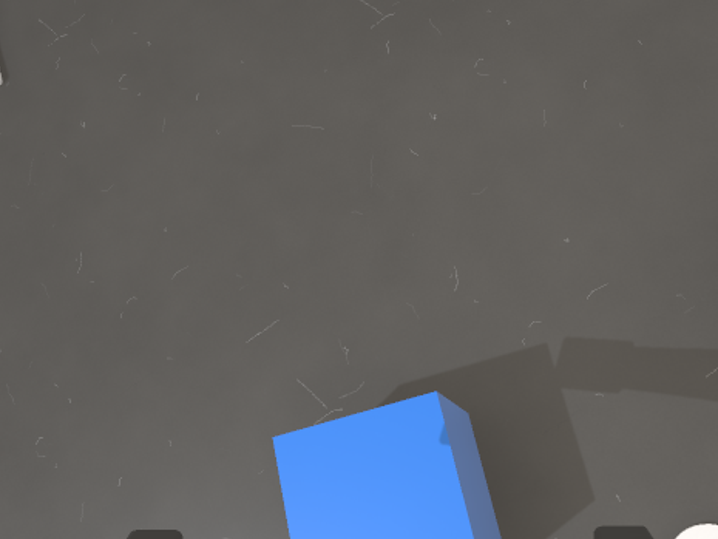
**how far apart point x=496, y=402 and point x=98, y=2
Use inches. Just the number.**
10

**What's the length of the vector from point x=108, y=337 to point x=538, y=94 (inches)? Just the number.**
7

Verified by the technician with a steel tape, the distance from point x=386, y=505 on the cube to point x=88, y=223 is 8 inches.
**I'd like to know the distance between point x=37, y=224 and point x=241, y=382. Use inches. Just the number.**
5

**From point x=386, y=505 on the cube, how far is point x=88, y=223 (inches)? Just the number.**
8

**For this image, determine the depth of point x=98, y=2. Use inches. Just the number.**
15

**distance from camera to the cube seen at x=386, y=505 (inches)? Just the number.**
9

